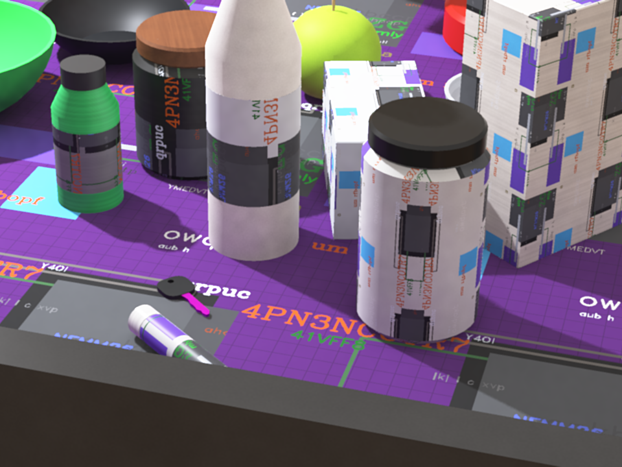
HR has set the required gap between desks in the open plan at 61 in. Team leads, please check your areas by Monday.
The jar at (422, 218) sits 35 in from the camera.
